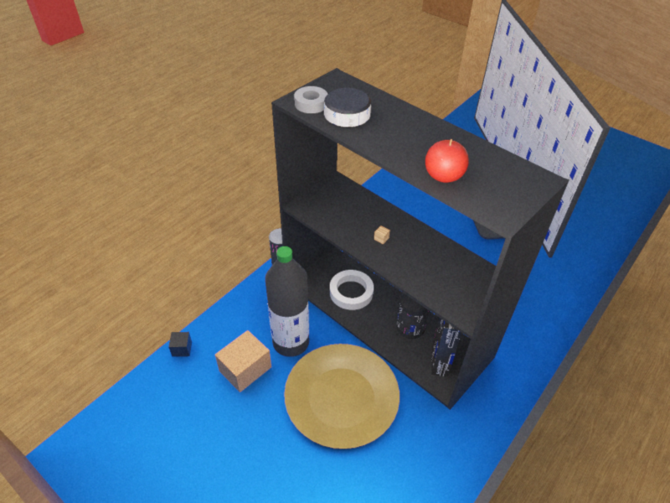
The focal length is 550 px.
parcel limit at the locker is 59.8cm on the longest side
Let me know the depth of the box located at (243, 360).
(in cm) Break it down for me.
Real span ≈ 10.9 cm
Endpoints: (224, 376), (263, 344)
Apparent span = √((263 - 224)² + (376 - 344)²) = 50 px
Distance from the camera = focal length · real span / apparent span = 550 · 10.9 / 50 = 119.9 cm
